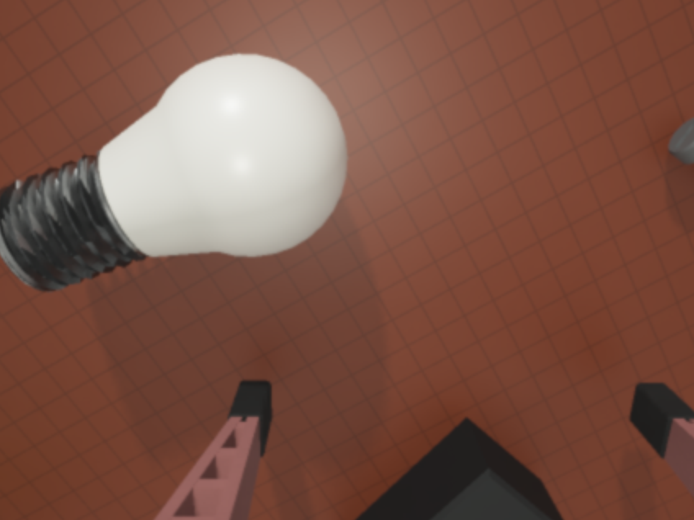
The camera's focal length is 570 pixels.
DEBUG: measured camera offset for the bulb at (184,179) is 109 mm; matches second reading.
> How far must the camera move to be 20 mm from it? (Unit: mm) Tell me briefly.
Going by the figure you gave, it's 89 mm.
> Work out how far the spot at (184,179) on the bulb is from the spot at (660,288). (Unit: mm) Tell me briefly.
133 mm
